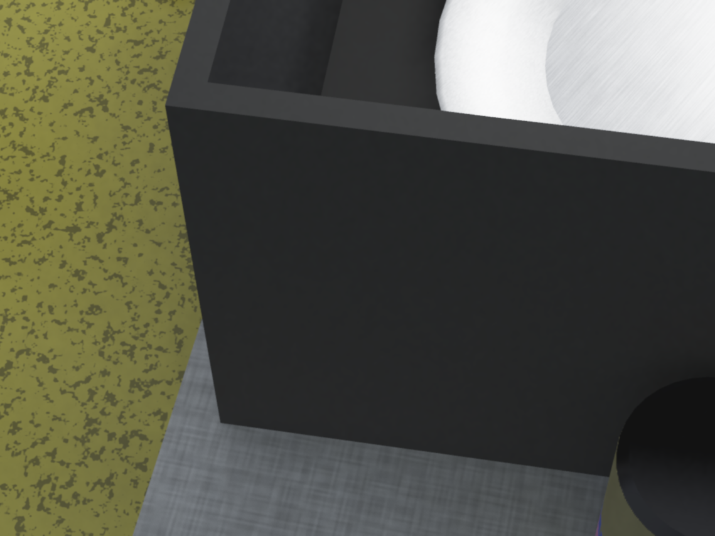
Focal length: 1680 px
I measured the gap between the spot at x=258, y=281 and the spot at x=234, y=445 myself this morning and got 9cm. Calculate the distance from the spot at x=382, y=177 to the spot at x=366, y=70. I get 21.2cm.
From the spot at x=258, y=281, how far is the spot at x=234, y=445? The stated value is 9cm.
